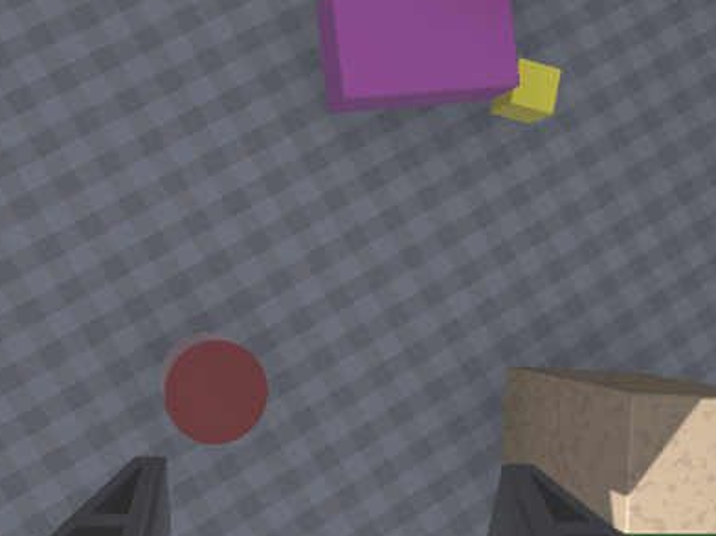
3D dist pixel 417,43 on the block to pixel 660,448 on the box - 6.5 inches.
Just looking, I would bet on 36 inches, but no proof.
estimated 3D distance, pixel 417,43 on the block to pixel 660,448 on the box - 6.5 inches.
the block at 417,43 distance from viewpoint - 11.6 inches.
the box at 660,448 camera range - 9.9 inches.
